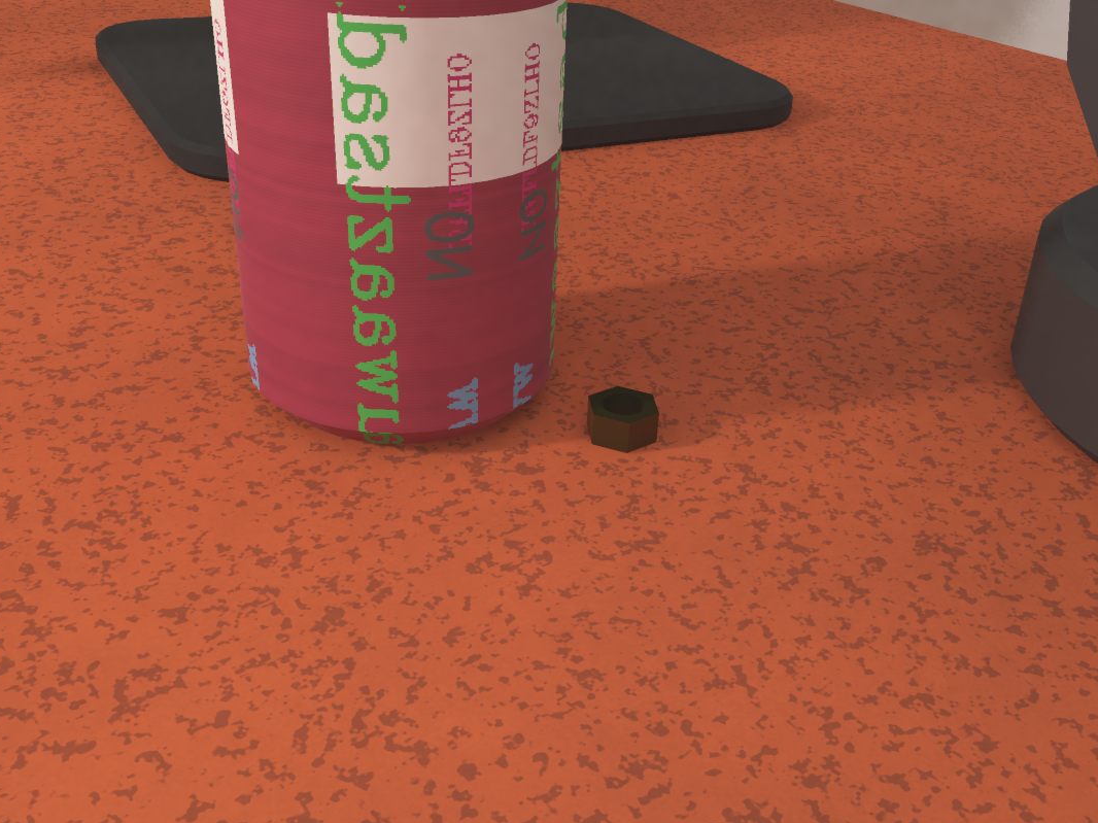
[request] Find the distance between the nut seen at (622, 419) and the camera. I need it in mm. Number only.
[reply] 227
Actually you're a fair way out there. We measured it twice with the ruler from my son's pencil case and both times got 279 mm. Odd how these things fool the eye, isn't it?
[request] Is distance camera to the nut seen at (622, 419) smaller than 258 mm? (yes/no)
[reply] No.
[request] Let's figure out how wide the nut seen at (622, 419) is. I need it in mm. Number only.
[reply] 17
